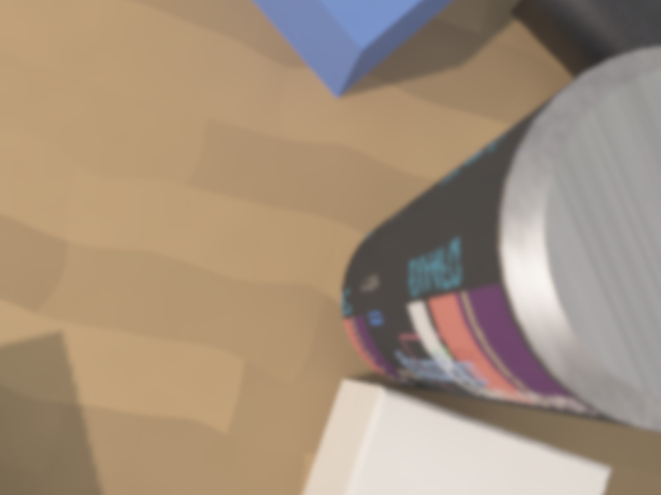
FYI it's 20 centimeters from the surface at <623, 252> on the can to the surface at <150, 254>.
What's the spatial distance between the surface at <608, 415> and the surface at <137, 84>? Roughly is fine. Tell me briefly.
I get 23 centimeters.
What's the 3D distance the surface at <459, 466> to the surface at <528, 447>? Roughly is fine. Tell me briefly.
It comes to 2 centimeters.
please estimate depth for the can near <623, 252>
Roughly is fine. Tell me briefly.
The camera is 13 centimeters from the can near <623, 252>.
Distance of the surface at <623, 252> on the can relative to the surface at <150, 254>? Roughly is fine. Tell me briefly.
Based on your figure, 20 centimeters.
